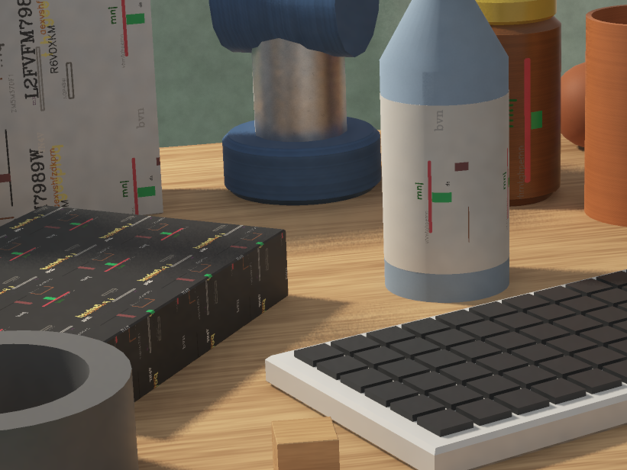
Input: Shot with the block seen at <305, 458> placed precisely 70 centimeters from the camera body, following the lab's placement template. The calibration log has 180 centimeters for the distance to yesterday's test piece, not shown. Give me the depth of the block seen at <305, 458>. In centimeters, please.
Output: 70
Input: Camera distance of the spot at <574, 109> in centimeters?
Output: 118
